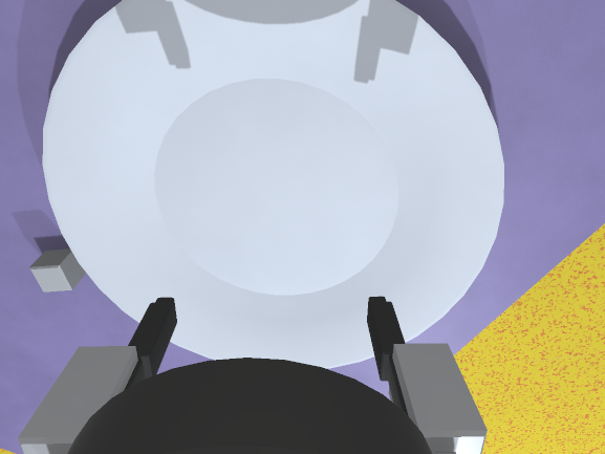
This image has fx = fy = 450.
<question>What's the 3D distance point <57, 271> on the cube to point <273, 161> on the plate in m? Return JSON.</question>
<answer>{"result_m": 0.161}</answer>
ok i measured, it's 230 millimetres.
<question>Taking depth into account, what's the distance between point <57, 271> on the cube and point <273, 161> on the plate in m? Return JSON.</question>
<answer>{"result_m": 0.23}</answer>
